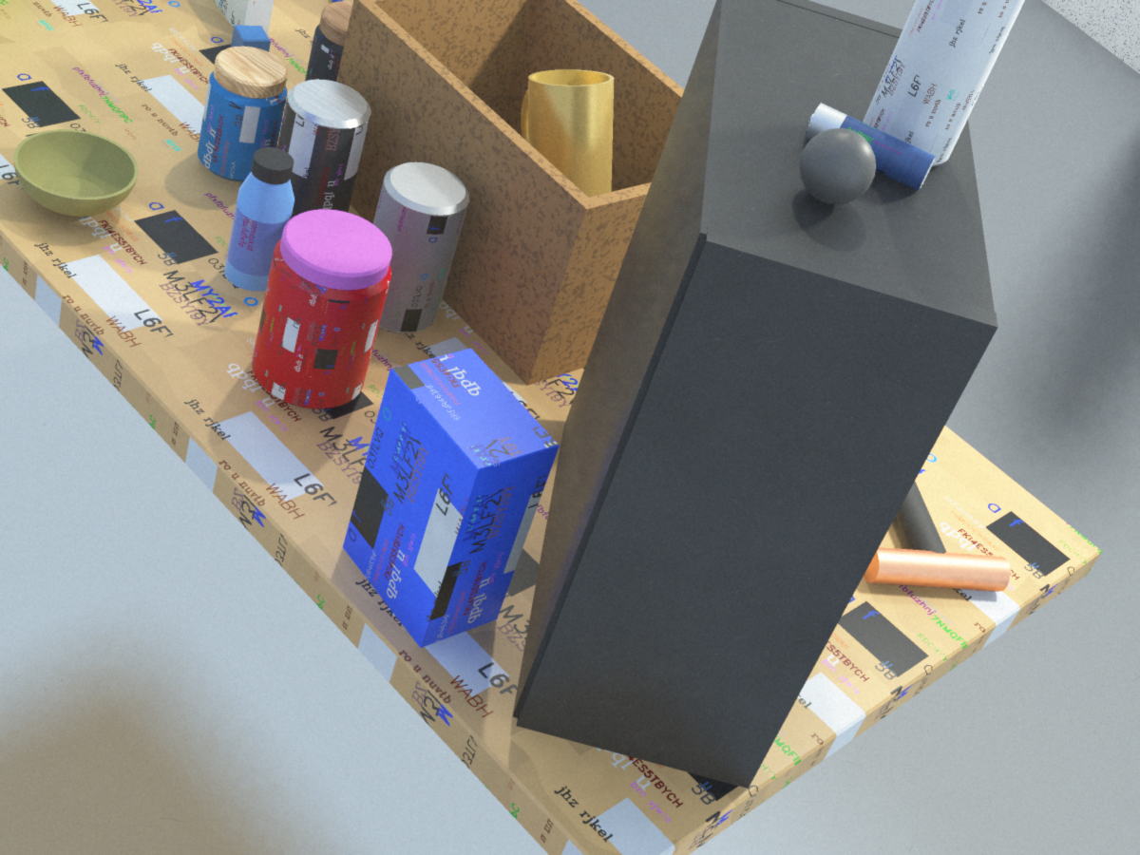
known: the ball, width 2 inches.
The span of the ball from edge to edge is 2 inches.
